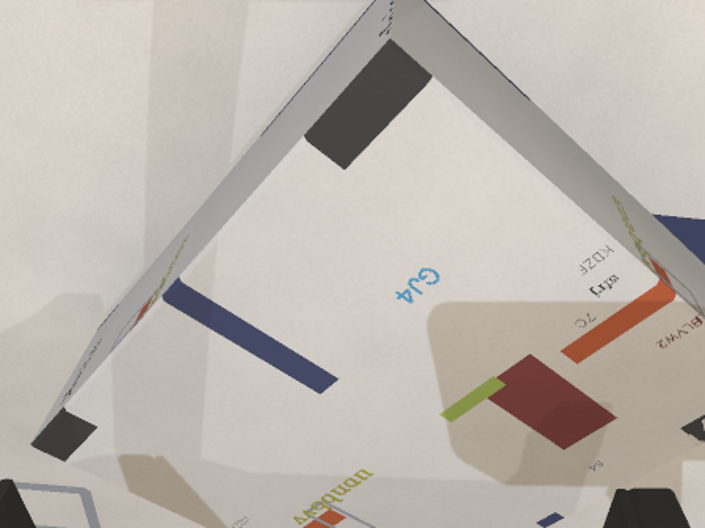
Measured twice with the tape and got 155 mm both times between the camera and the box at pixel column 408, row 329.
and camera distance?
155 mm
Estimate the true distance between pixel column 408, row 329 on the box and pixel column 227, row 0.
92 mm
